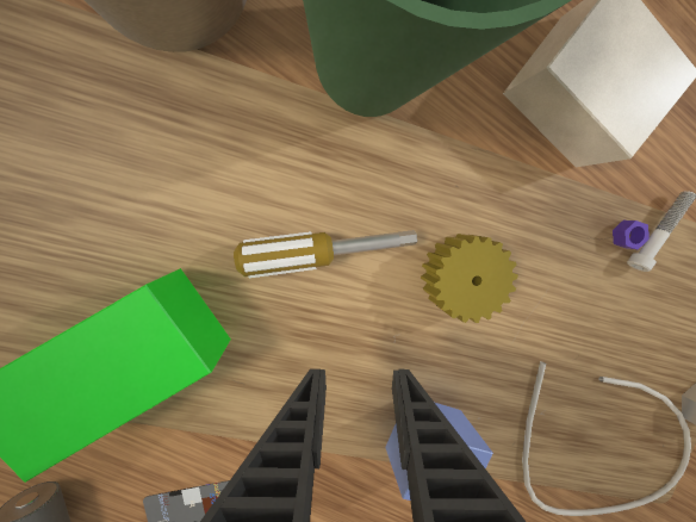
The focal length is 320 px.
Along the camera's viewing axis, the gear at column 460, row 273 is 7 in out.
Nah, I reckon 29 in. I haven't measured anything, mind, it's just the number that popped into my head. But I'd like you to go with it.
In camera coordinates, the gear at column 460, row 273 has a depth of 7 in.
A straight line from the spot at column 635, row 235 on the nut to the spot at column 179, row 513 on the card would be 13 in long.
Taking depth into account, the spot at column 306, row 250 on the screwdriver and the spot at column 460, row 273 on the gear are 3 in apart.
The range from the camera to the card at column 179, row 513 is 8 in.
